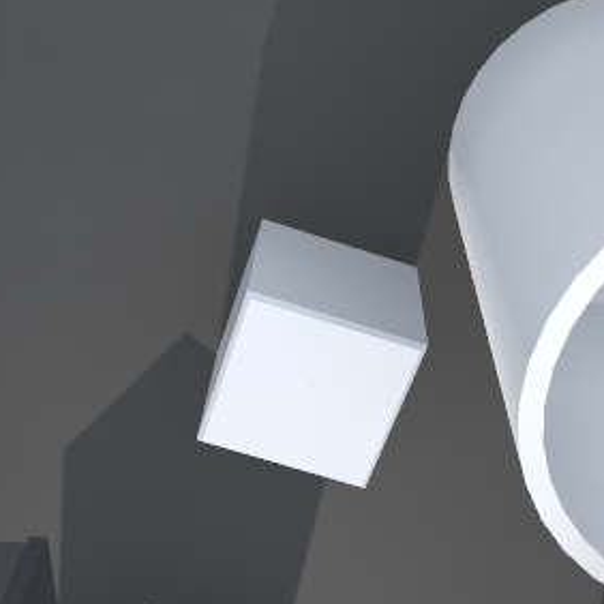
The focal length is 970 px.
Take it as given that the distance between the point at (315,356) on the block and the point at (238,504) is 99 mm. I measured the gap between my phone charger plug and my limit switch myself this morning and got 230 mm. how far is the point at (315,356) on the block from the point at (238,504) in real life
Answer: 99 mm
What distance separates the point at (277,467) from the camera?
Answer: 309 mm
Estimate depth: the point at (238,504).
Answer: 316 mm
